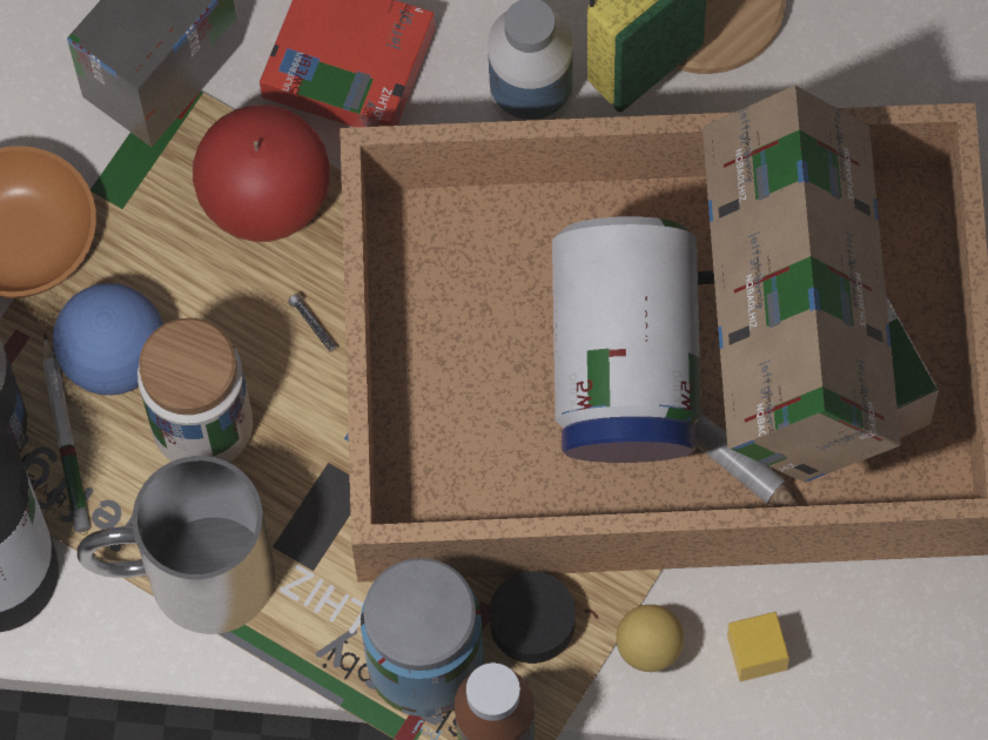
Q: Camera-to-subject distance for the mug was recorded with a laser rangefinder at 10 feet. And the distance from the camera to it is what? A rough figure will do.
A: 10 feet.
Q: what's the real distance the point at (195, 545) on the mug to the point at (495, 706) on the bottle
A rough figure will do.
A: Approximately 1 foot.
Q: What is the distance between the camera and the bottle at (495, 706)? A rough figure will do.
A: Approximately 9 feet.
